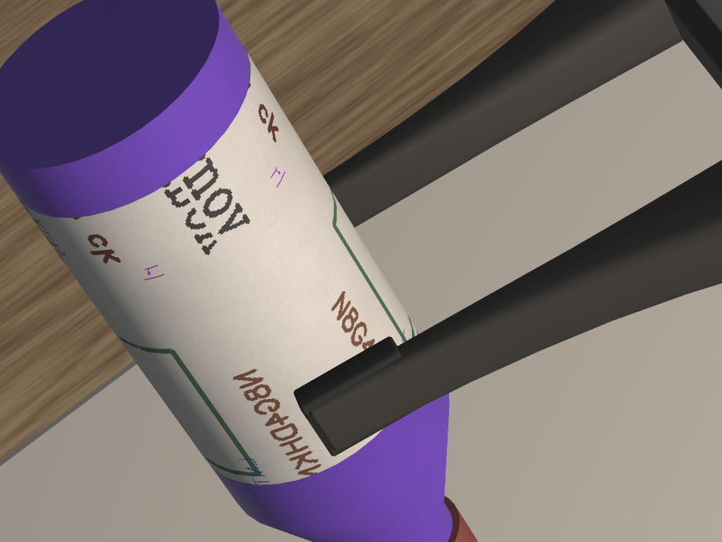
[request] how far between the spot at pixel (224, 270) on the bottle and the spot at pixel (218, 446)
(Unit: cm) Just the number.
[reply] 5.7
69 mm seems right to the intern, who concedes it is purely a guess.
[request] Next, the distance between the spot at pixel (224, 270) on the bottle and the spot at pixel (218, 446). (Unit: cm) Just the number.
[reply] 5.7
